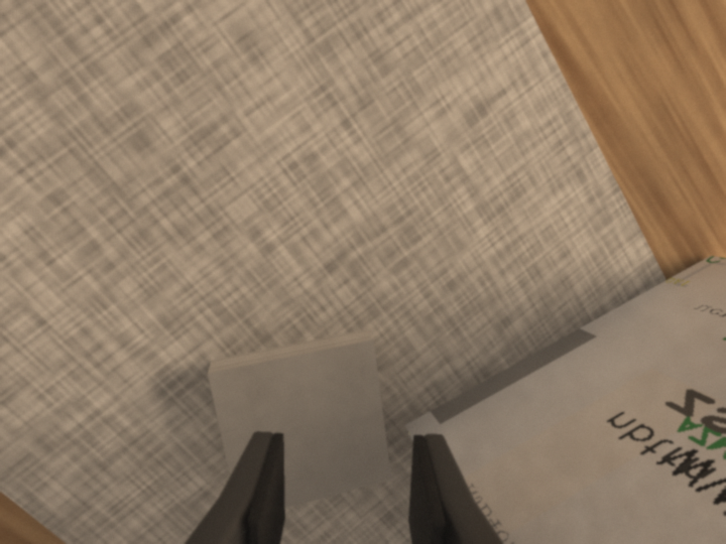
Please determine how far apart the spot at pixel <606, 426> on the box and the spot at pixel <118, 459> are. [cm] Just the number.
13.5
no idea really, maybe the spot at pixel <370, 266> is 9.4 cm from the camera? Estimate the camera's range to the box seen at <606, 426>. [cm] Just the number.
11.4
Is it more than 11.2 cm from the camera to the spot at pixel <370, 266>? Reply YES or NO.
YES
